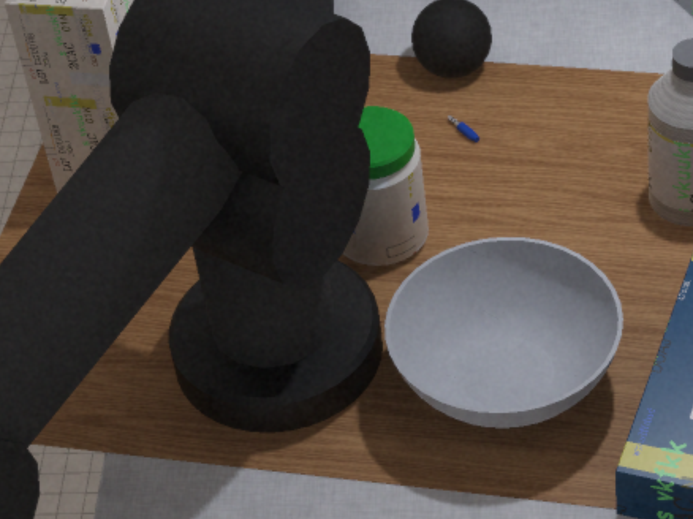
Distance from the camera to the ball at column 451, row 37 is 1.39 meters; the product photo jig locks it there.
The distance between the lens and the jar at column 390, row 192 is 1.27 meters.
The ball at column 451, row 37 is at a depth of 1.39 meters.
